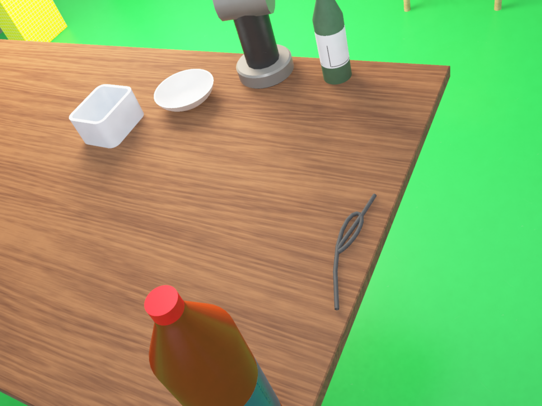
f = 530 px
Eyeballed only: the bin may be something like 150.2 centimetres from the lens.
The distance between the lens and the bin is 112 centimetres.
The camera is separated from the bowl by 122.1 centimetres.
